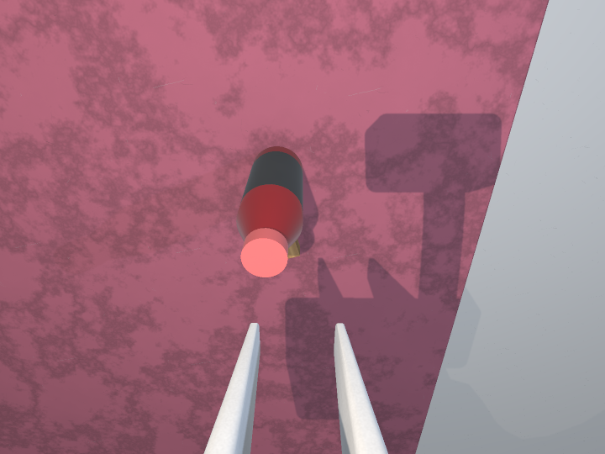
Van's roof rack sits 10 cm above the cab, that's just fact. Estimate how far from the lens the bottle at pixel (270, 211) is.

Measured from the camera, the bottle at pixel (270, 211) is 27.2 cm away.

